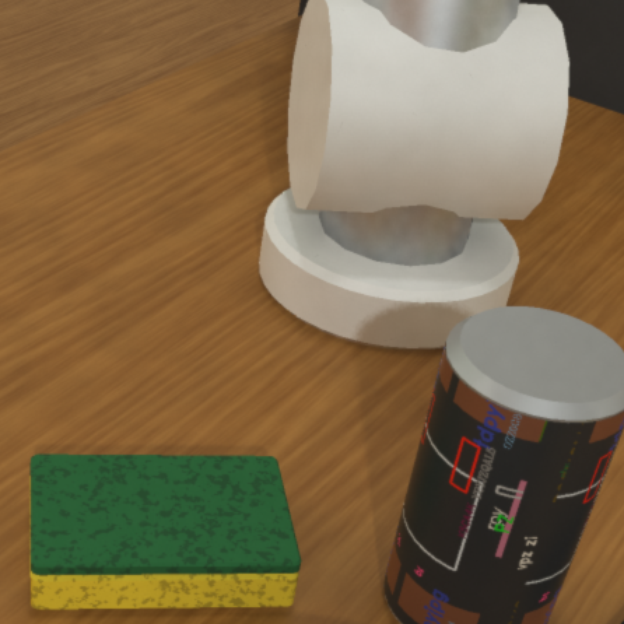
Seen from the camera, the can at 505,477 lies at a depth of 41.9 cm.
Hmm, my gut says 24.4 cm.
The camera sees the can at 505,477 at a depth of 41.9 cm.
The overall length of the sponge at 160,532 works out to 10.1 cm.
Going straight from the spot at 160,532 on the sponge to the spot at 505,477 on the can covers 13.5 cm.
